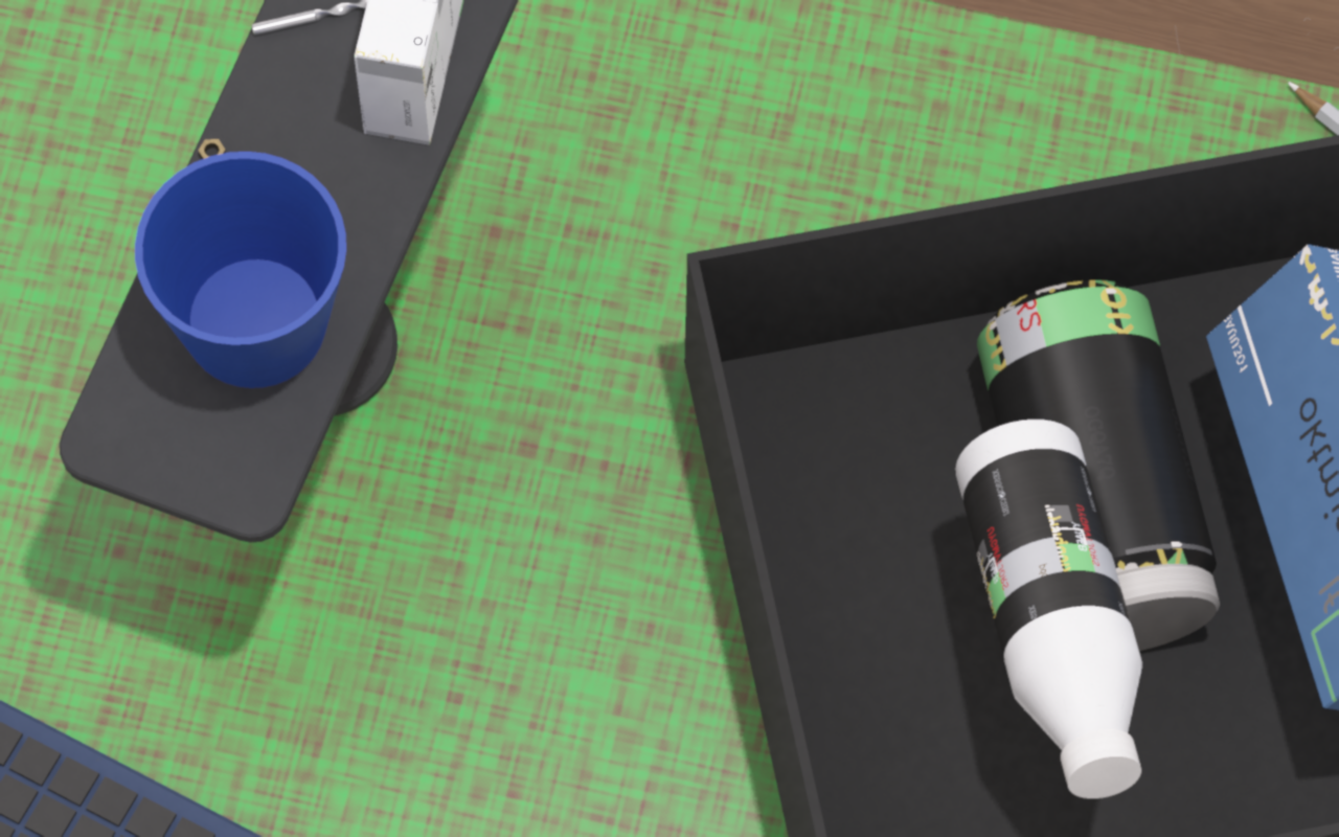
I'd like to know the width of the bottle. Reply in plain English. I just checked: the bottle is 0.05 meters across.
0.05 meters wide.
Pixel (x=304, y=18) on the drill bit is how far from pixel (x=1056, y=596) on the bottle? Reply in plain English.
0.38 meters
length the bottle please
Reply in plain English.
0.16 meters end to end.
